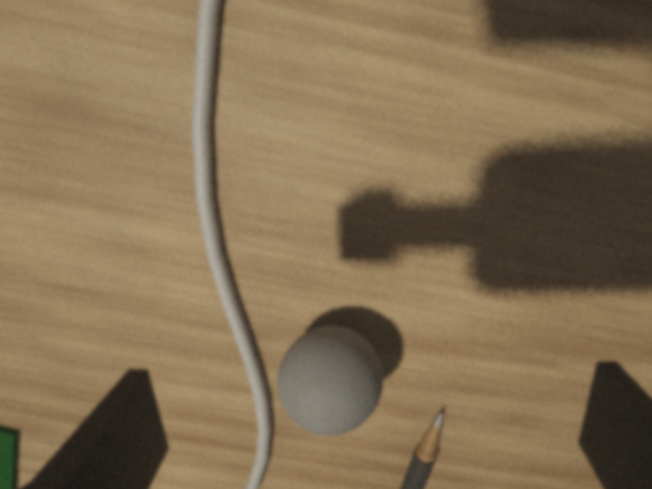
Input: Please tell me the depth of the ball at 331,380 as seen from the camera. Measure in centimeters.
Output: 15.1 centimeters.
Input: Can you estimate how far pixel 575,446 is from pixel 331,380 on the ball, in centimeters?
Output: 12.8 centimeters.
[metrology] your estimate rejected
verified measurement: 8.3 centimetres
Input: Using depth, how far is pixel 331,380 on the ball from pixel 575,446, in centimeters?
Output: 8.3 centimeters.
